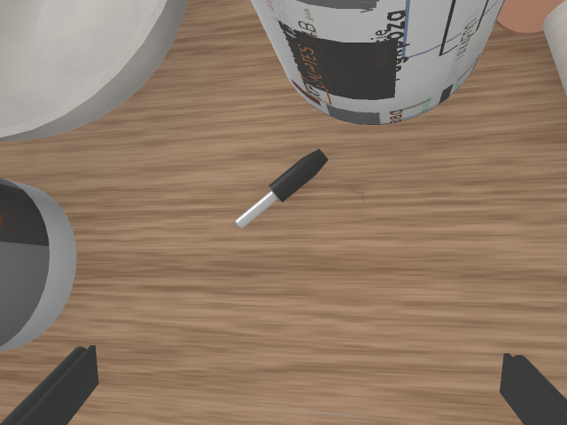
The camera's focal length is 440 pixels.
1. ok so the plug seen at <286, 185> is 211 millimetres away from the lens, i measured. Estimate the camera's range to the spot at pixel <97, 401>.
approx. 228 millimetres
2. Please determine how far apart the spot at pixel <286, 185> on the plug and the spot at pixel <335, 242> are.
approx. 36 millimetres
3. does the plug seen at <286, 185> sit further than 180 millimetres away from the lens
yes
